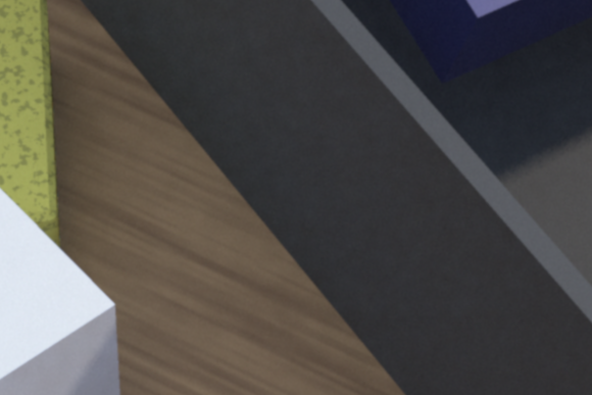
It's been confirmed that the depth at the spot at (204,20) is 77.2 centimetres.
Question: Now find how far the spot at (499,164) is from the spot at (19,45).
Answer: 10.4 centimetres

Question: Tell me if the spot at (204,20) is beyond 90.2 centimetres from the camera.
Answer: nope

